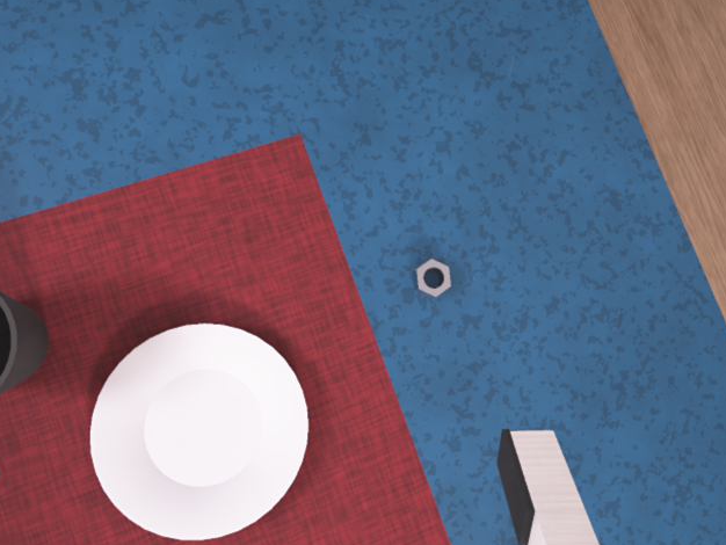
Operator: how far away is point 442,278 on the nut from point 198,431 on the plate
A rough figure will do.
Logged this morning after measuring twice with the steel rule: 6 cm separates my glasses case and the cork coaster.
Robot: The distance from point 198,431 on the plate to point 442,278 on the nut is 21 cm.
